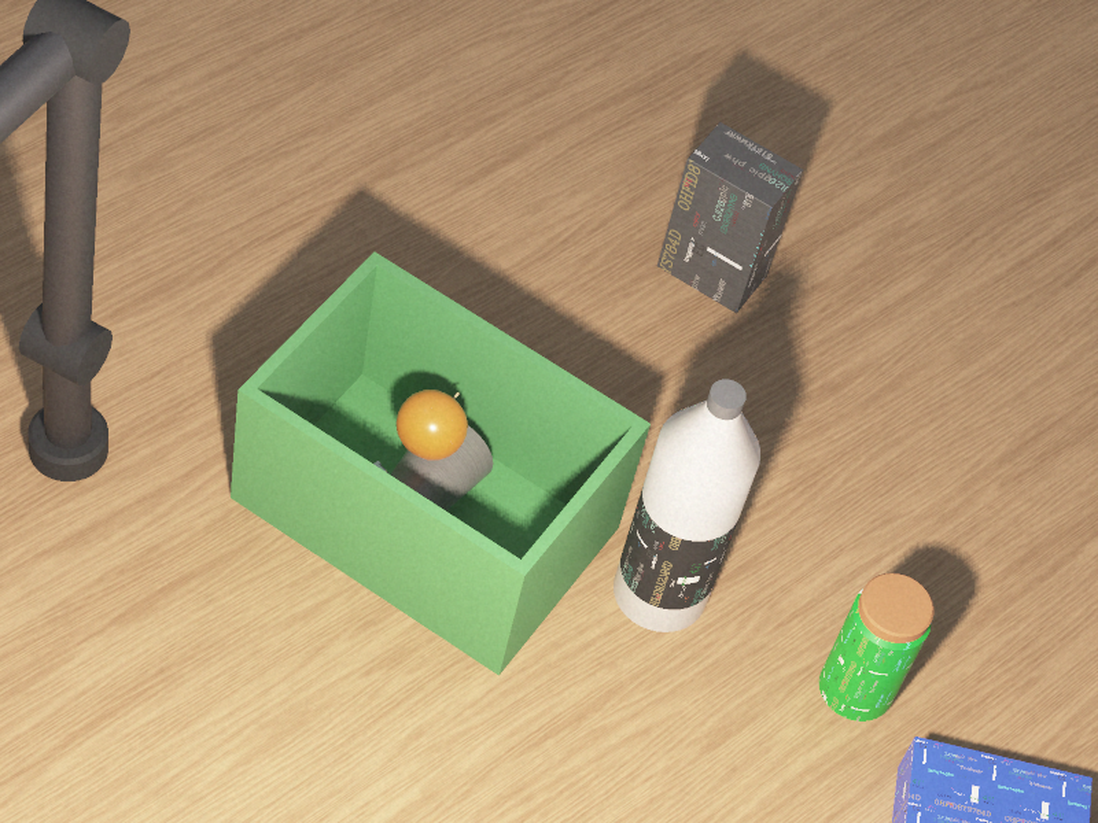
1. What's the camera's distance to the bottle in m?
Around 2.08 metres
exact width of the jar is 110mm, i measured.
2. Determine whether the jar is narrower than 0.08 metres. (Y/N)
N
